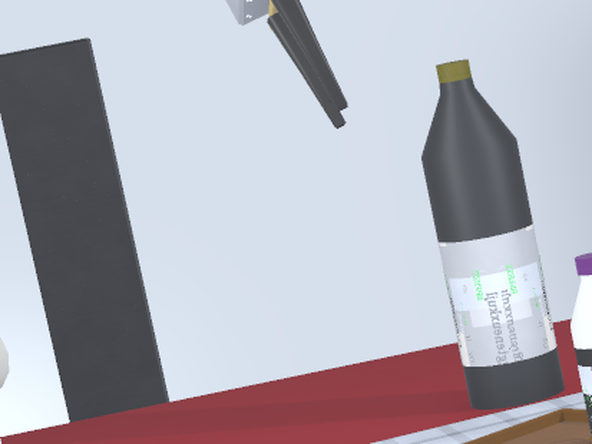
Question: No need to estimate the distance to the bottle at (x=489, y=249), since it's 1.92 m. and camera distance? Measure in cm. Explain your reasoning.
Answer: Depth ≈ 192.0 cm (your figure)
There's nothing to calculate: the depth is 192.0 cm.
